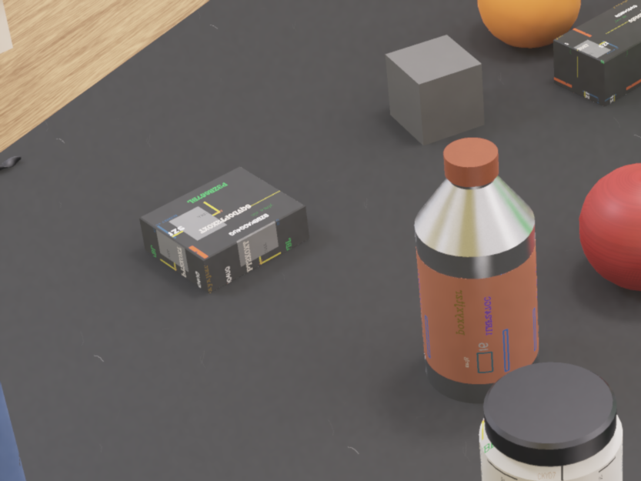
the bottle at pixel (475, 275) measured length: 160 mm
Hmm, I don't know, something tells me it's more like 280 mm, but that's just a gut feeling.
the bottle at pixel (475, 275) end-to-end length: 160 mm
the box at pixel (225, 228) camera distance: 1203 mm
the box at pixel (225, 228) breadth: 92 mm
